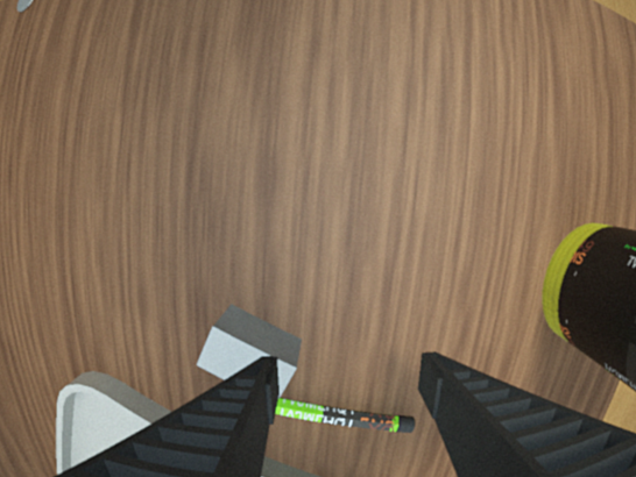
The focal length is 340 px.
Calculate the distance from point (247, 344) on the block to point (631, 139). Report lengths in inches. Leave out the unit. 9.3
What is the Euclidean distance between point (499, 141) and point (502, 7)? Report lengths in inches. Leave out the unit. 2.9
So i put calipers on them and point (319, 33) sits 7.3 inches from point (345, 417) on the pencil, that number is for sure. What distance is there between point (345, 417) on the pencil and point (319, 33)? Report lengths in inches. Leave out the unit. 7.3
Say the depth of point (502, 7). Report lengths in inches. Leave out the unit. 5.1
